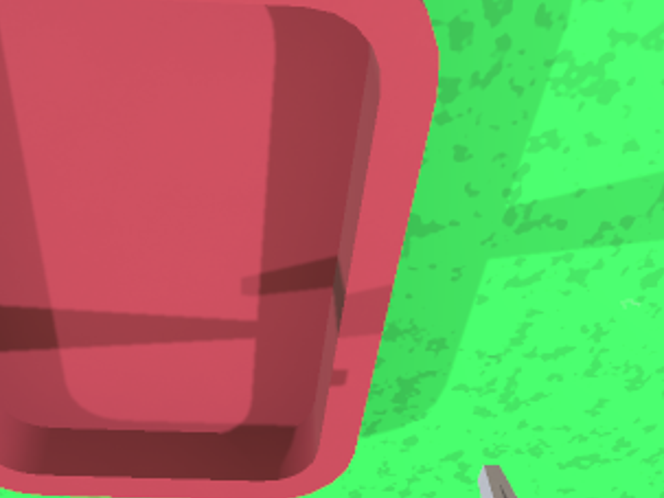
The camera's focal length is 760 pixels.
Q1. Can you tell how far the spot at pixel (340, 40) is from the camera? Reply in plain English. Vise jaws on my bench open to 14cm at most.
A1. Seen from the camera, the spot at pixel (340, 40) lies at a depth of 12.2cm.

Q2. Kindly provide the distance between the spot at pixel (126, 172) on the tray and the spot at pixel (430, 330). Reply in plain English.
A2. Taking depth into account, the spot at pixel (126, 172) on the tray and the spot at pixel (430, 330) are 7.2cm apart.

